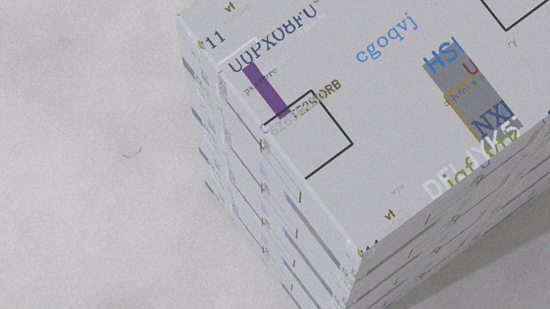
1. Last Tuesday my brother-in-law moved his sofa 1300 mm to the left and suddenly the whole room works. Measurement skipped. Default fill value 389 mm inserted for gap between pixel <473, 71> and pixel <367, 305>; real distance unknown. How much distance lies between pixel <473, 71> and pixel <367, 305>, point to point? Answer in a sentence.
The distance is about 134 mm.
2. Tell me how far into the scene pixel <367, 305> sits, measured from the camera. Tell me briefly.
Somewhere near 514 mm.
